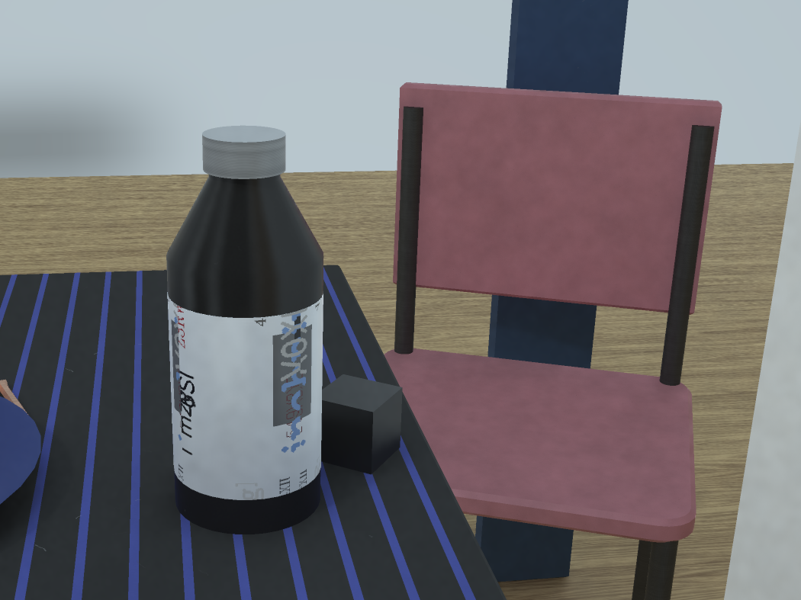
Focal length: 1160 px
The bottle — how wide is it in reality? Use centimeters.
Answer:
I'd put it at 5.7 cm.
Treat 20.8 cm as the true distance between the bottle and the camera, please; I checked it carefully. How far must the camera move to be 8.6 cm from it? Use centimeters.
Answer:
It works out to 12.2 cm.
